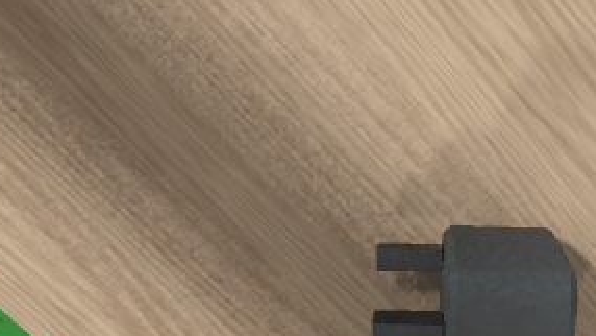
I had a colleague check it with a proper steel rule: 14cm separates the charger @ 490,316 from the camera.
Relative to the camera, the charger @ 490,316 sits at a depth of 14cm.
